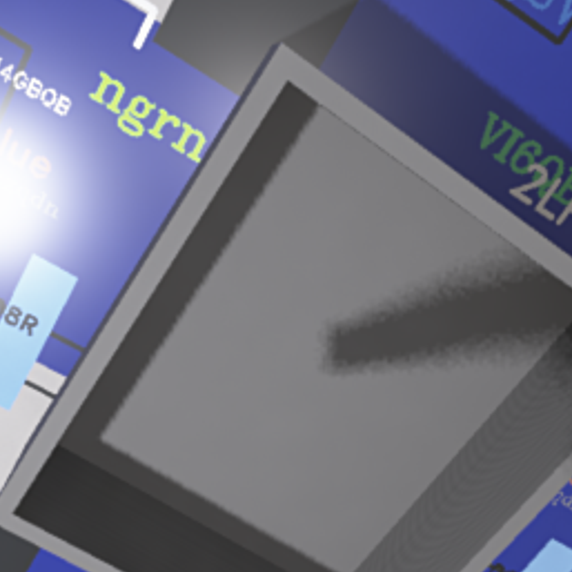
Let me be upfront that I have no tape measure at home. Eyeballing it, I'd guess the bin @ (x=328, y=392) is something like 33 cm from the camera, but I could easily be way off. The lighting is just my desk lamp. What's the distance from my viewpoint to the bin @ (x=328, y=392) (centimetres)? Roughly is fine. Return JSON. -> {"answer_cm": 28}
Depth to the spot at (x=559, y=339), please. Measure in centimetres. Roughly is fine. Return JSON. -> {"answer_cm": 28}
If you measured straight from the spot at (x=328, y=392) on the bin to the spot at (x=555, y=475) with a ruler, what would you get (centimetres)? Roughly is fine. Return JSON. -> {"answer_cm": 8}
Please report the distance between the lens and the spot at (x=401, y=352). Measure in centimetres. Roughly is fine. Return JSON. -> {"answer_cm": 28}
